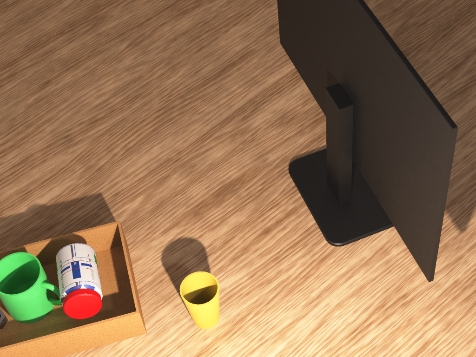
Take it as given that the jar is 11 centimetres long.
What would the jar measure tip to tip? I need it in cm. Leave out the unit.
11

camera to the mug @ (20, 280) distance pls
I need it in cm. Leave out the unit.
136

